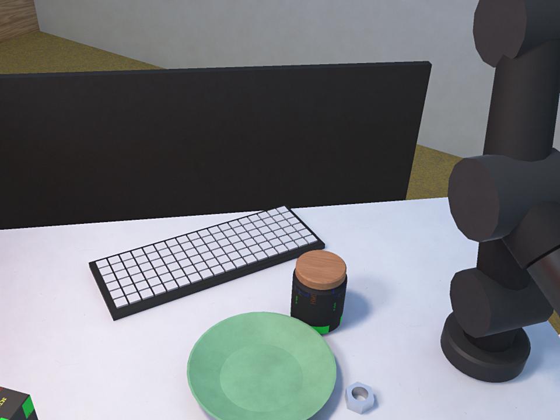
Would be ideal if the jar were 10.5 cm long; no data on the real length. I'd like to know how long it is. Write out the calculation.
Depth ≈ 79.9 cm
Edge pixels: (313, 327), (323, 250)
Size in the image = √((323 - 313)² + (327 - 250)²) = 78 px
Focal length ≈ 580 px
Actual size = depth × size in the image / focal length = 79.9 × 78 / 580 = 10.7 cm
